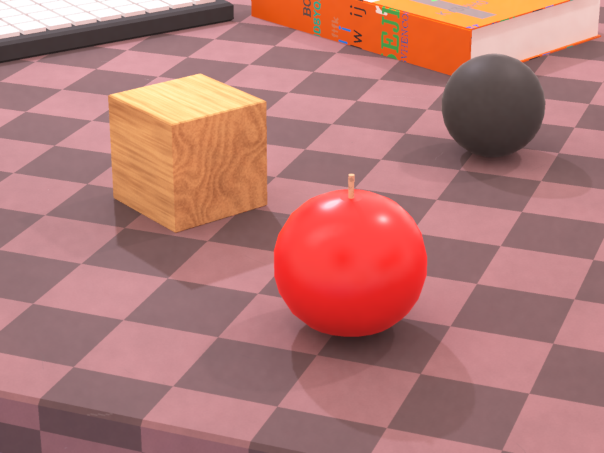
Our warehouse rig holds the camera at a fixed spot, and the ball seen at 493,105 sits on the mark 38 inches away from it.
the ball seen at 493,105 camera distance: 38 inches
